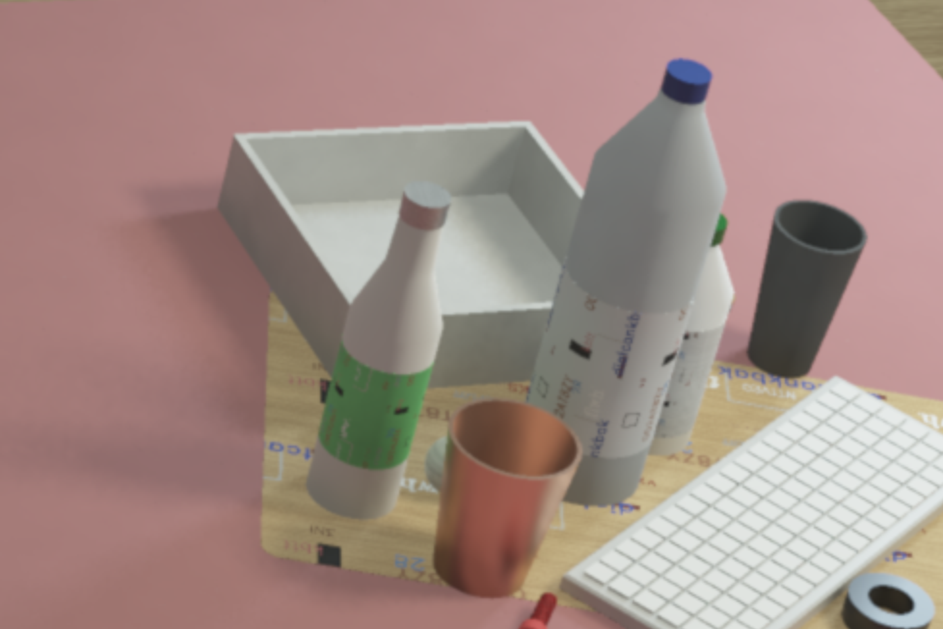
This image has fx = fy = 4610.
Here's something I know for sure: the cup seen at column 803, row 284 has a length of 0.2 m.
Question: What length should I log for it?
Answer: 0.2 m.

